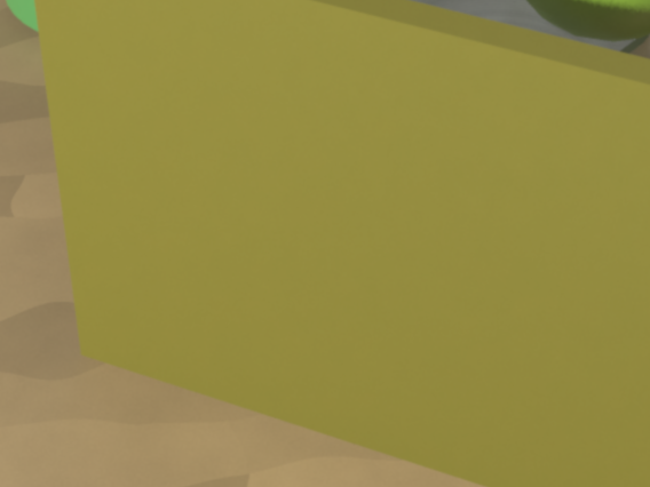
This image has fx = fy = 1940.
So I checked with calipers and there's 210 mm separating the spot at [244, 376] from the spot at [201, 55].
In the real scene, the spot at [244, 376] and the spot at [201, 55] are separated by 210 mm, point to point.
